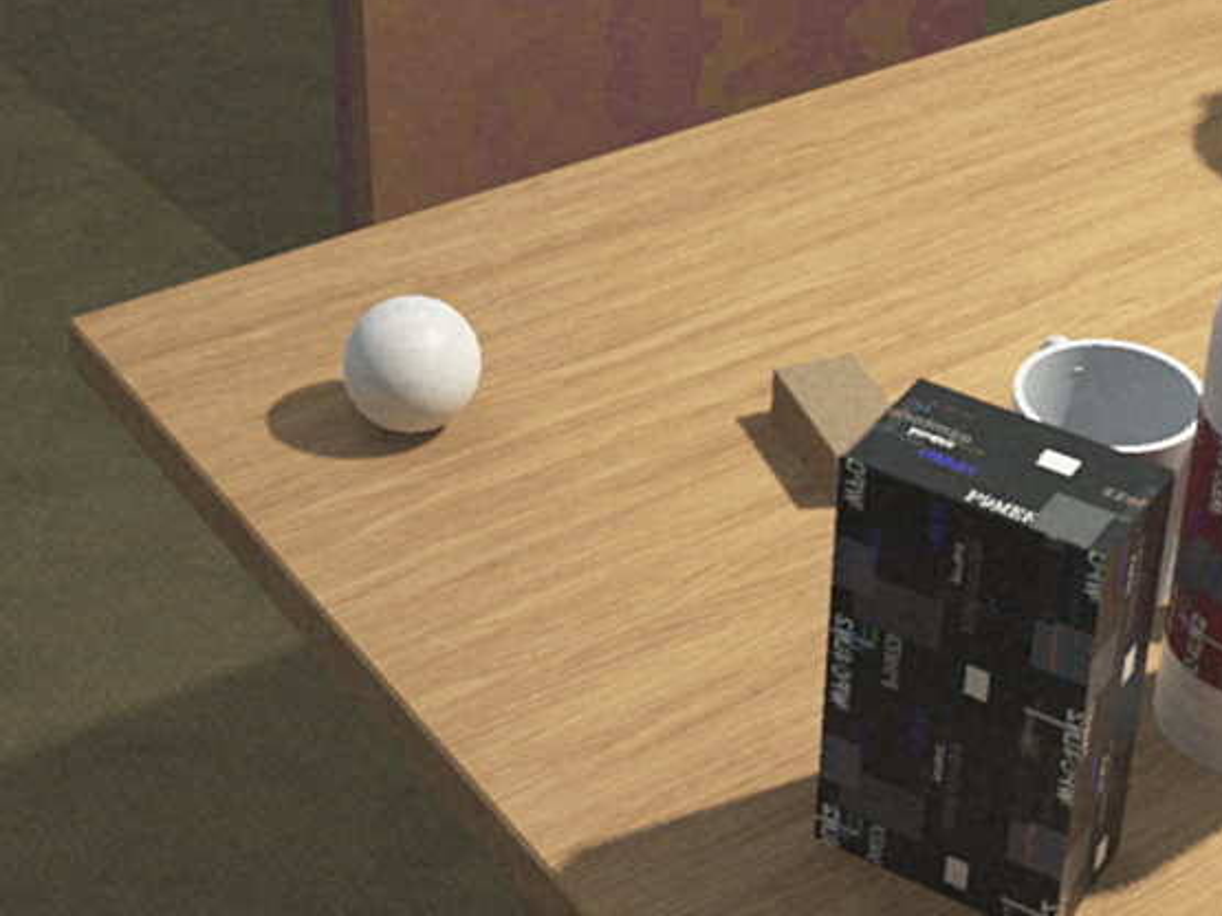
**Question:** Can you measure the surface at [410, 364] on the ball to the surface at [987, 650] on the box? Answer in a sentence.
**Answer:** The straight-line distance between the surface at [410, 364] on the ball and the surface at [987, 650] on the box is 35.7 cm.

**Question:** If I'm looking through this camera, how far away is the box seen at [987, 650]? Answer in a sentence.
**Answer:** Measured from the camera, the box seen at [987, 650] is 86.8 cm away.

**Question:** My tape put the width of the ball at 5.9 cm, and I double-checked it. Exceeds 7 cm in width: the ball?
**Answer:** no

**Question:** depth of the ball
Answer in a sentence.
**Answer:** The camera is separated from the ball by 111.3 cm.

